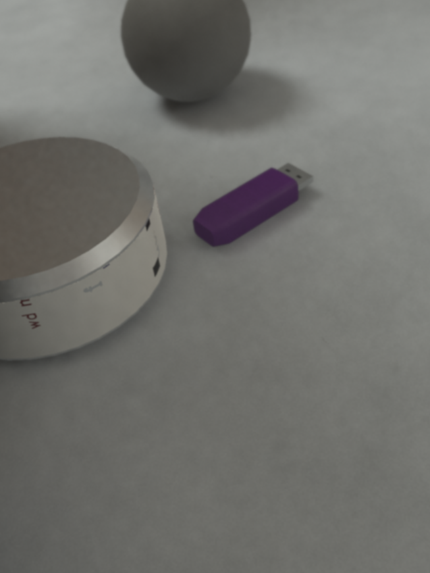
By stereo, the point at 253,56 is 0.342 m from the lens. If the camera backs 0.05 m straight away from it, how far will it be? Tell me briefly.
That would be 0.392 m.
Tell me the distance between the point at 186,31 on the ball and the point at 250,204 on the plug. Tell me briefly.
It comes to 0.089 m.
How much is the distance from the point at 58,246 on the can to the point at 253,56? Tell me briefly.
0.197 m
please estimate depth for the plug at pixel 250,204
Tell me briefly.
0.235 m from the camera.
